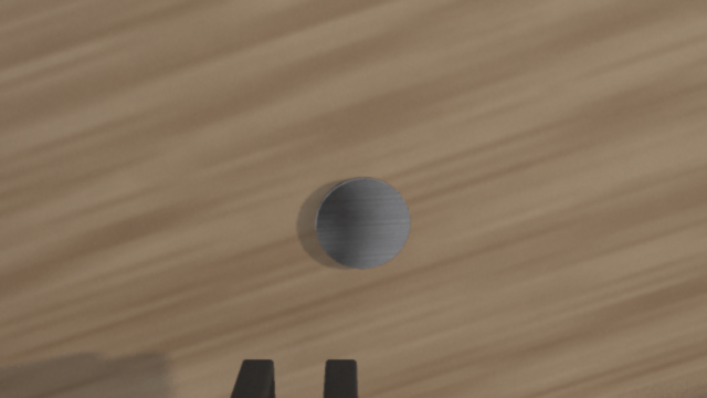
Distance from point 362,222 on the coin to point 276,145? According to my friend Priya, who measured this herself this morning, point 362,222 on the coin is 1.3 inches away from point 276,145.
Straight line: 1.3 inches.
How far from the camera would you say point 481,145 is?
It's 5.3 inches away.
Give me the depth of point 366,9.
4.9 inches from the camera.
